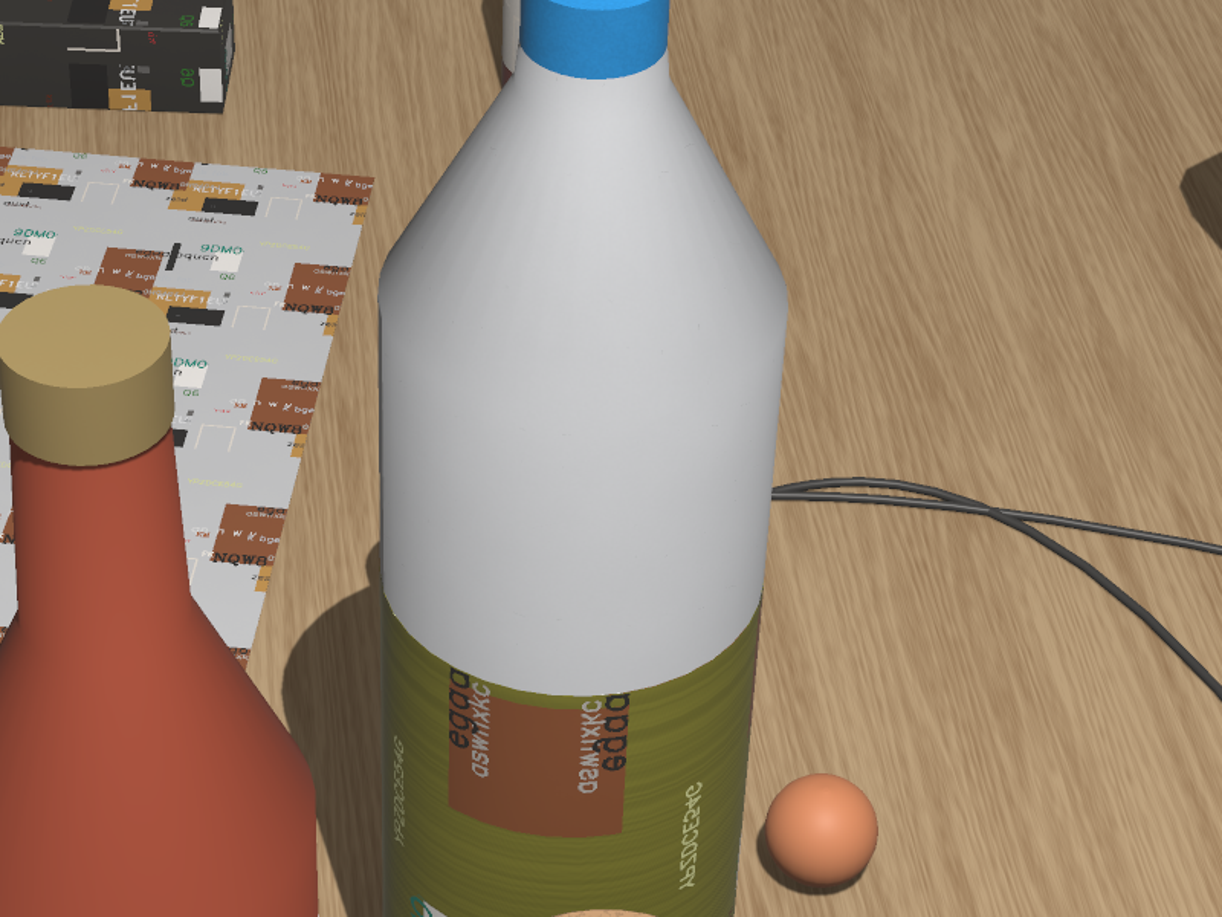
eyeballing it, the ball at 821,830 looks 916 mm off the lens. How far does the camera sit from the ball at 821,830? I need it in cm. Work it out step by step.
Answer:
True size ≈ 3.0 cm
Endpoints: (766, 830), (877, 830)
Size in the image = 877 - 766 = 111 px
Focal length ≈ 3240 px
Distance = focal length * true size / size in the image = 3240 * 3.0 / 111 = 87.6 cm
